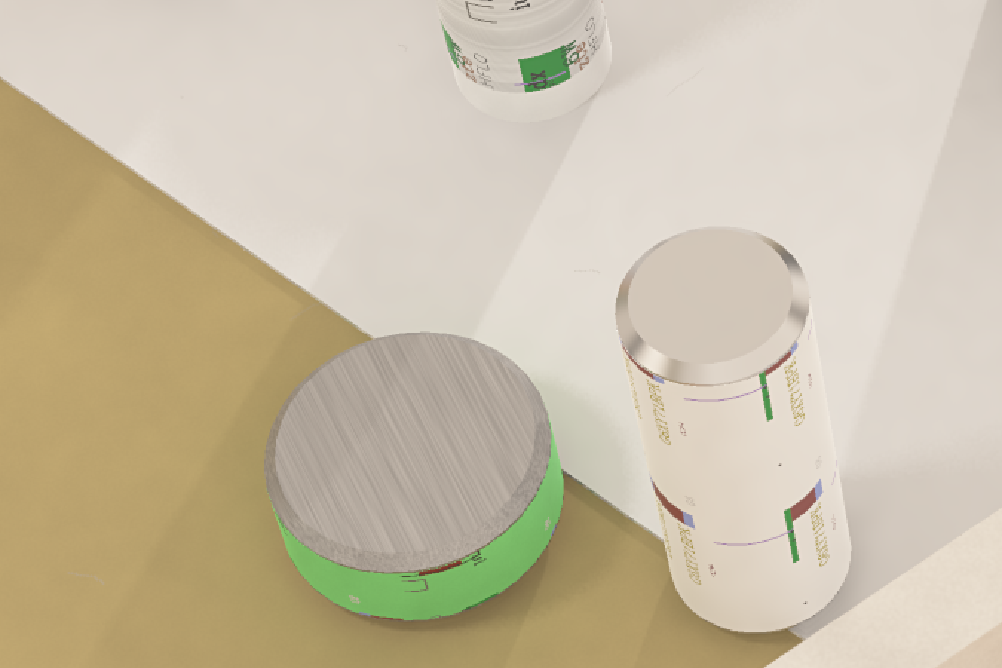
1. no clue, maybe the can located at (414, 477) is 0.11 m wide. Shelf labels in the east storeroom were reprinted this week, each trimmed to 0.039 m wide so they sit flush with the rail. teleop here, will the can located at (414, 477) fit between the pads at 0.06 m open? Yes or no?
no
